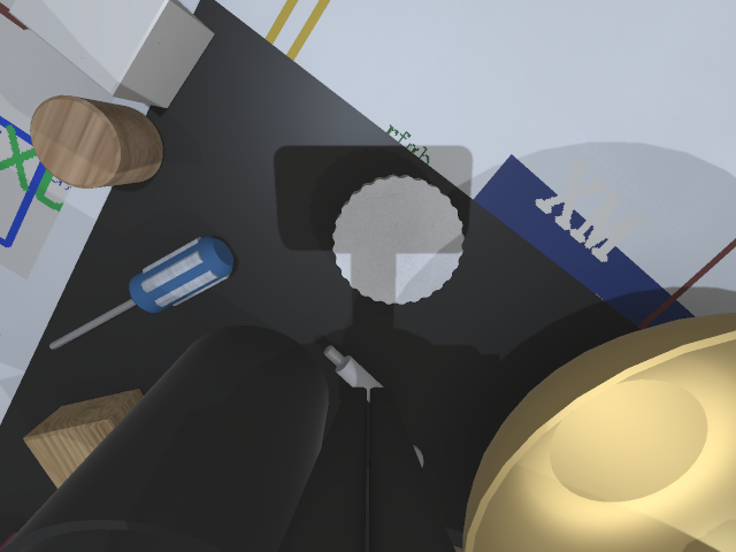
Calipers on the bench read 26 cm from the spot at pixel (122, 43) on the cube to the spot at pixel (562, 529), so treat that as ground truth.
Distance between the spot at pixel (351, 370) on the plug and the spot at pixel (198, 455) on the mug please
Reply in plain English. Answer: Straight-line distance, the spot at pixel (351, 370) on the plug to the spot at pixel (198, 455) on the mug: 7.1 cm.
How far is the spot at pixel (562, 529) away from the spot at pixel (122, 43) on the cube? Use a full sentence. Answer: The straight-line distance between the spot at pixel (122, 43) on the cube and the spot at pixel (562, 529) is 26 cm.
